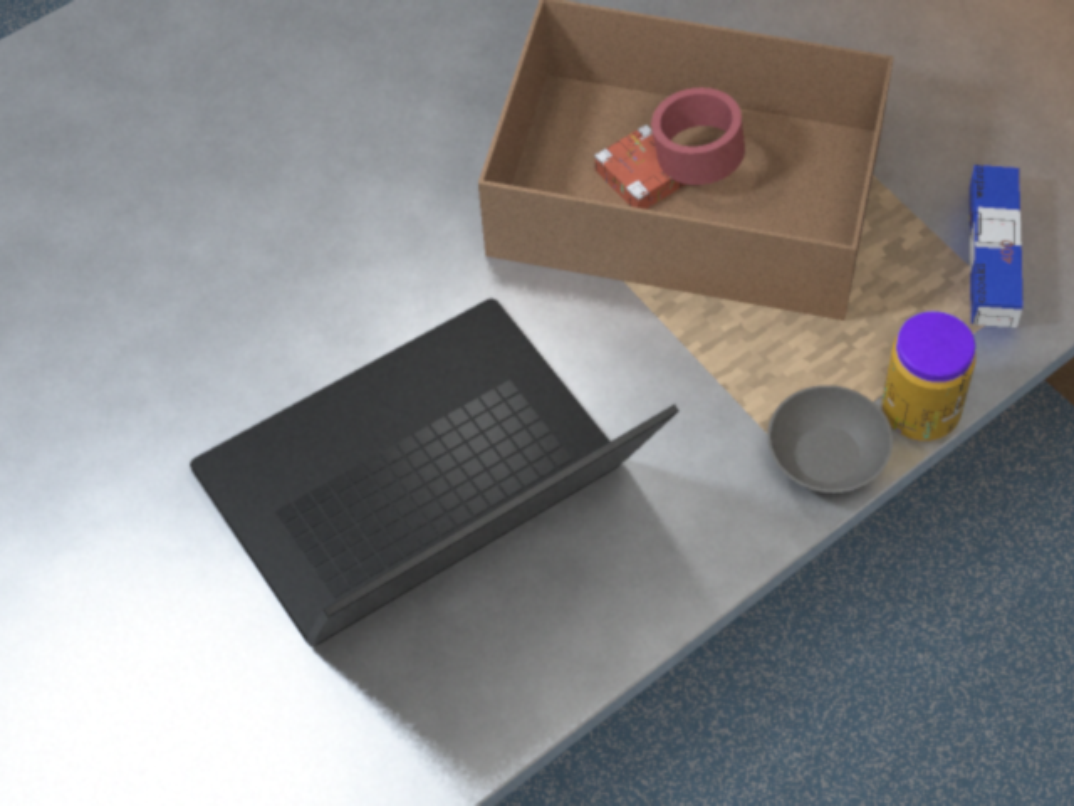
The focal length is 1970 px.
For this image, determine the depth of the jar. Approx. 1.85 m
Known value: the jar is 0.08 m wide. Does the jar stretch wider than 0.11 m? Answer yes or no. No
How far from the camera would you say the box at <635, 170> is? Approx. 2.14 m
